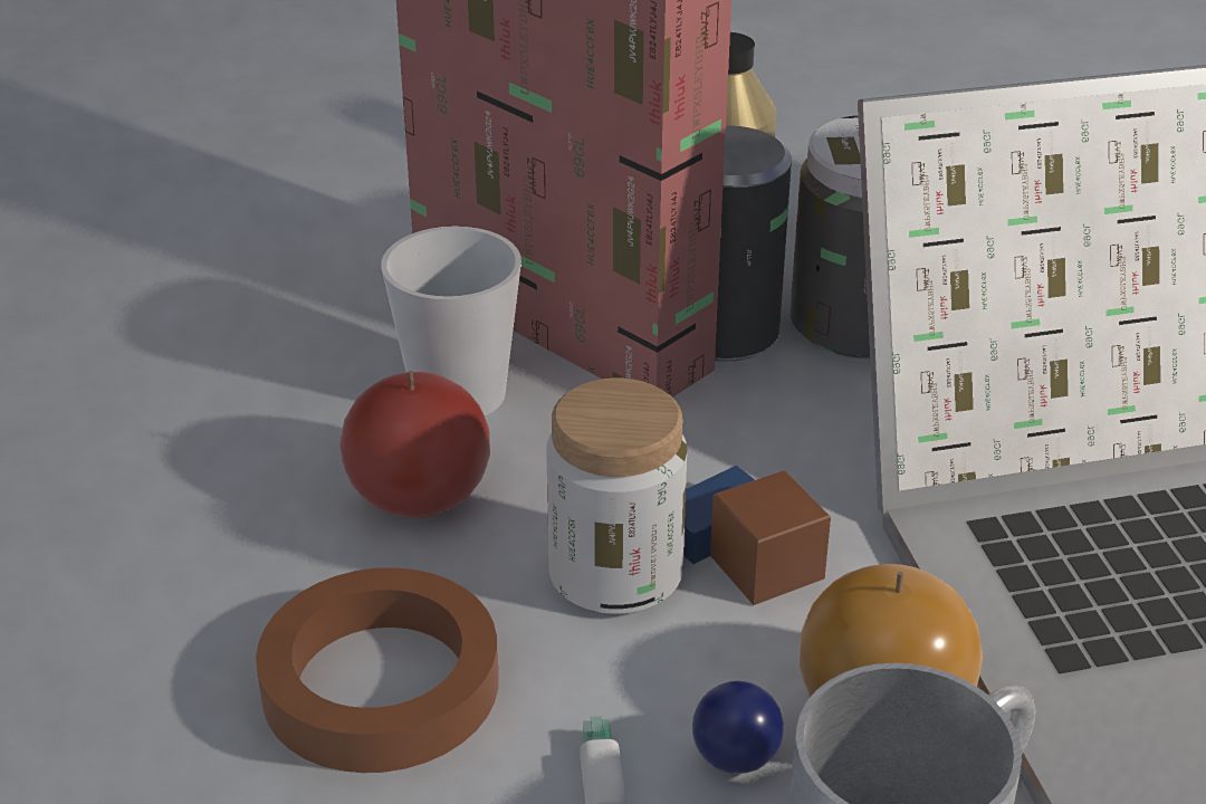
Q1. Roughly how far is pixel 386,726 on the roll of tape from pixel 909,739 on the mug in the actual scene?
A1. 8.8 inches

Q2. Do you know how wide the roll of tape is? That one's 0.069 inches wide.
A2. About 4.1 inches, going by the photo. Is 0.069 inches a typo?

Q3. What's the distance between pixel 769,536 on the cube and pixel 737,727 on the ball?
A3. 4.7 inches

